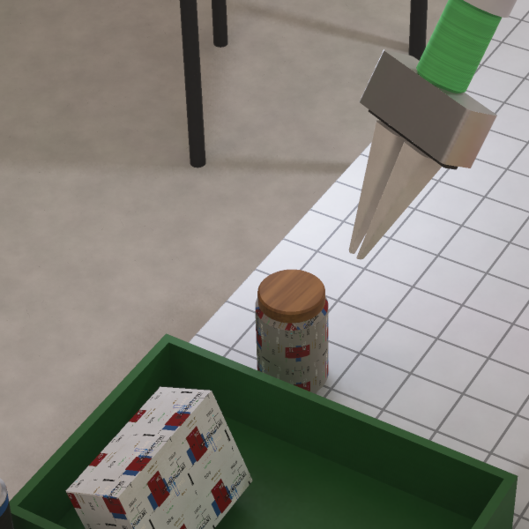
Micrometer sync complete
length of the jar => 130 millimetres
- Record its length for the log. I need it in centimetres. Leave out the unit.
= 13
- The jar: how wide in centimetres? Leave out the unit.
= 8
